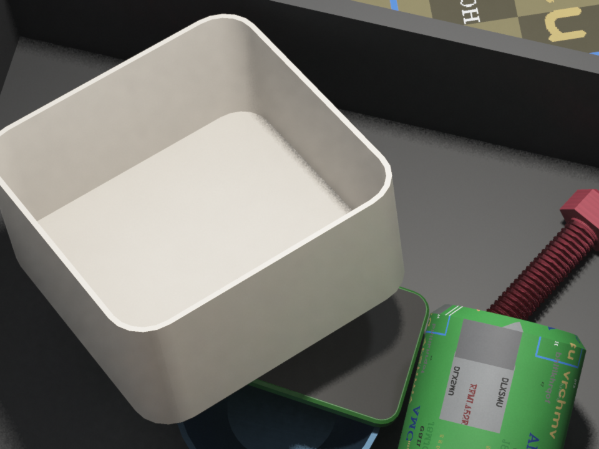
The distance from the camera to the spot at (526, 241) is 128.2 cm.
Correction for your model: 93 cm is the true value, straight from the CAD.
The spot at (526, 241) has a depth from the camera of 93 cm.
